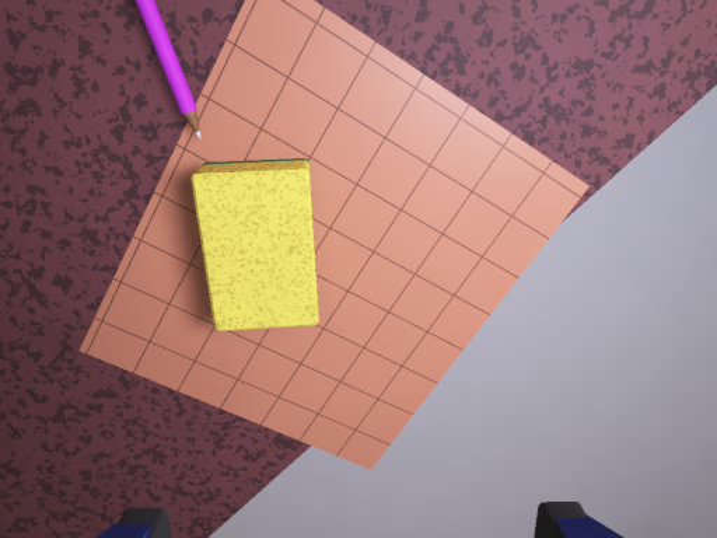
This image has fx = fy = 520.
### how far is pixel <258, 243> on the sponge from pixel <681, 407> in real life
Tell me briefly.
Around 58.4in, point to point.

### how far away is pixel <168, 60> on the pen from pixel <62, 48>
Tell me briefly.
The distance is about 2.7in.

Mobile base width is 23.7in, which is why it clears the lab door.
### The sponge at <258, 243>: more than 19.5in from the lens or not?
No

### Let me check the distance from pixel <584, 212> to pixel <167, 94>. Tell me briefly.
roughly 41in

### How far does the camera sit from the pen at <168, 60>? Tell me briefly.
Around 12.6in.

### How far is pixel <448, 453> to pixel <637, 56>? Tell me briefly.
approx 49.1in

